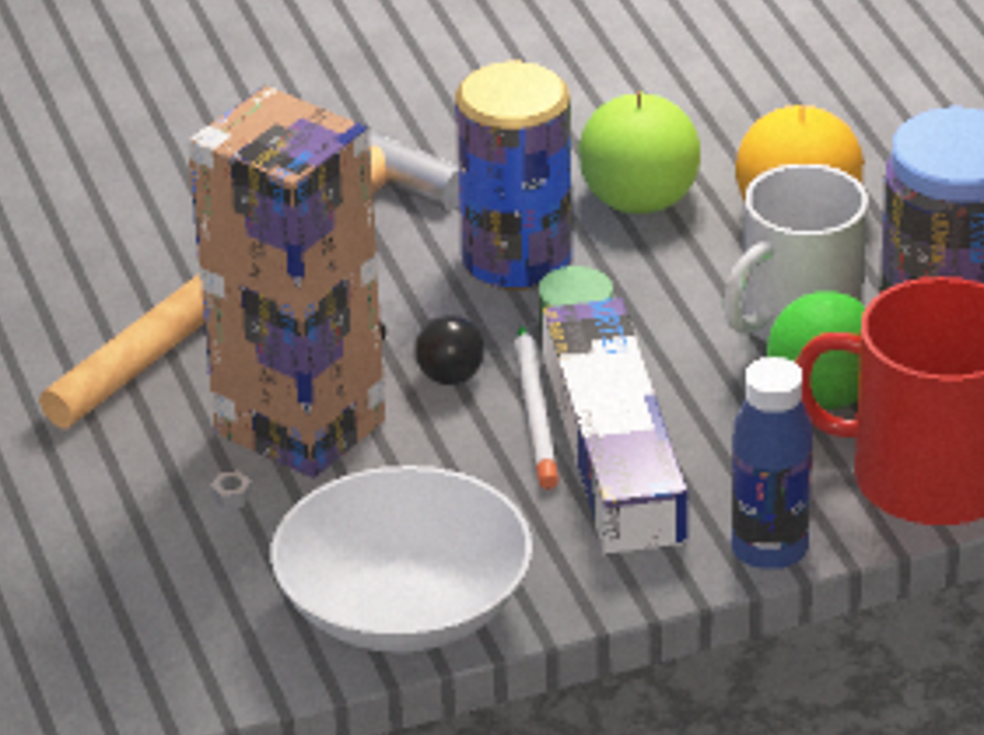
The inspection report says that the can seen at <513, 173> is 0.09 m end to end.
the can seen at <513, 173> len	0.09 m
